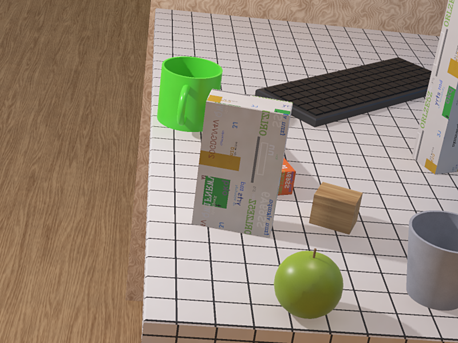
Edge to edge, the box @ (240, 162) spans 4 inches.
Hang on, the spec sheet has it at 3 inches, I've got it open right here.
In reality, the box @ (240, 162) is 3 inches wide.
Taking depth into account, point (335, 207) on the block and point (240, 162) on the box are 4 inches apart.
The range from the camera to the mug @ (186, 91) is 41 inches.
